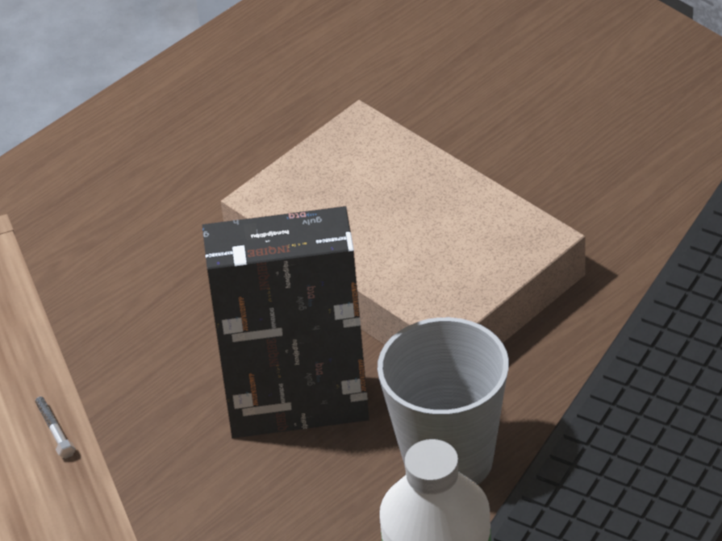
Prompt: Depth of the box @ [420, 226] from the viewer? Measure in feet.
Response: 5.9

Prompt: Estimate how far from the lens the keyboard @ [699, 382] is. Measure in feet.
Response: 5.7

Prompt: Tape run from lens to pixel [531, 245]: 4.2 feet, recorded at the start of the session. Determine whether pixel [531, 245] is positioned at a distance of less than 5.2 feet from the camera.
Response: Yes.

